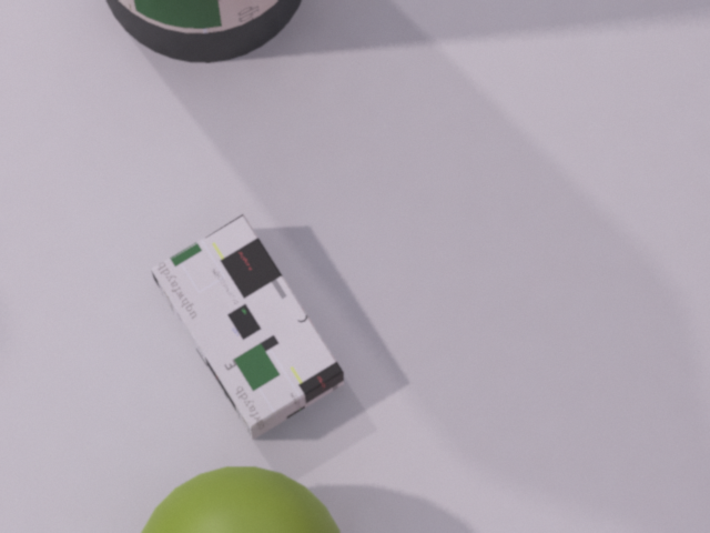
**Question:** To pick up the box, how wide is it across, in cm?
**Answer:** I'd estimate 4.4 centimeters.

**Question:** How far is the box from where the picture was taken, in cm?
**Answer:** Depth: 117.7 centimeters.

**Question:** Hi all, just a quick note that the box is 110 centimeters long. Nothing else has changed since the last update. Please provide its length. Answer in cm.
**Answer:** It looks closer to 7.8 centimeters, so I'd double-check that 110 centimeters.

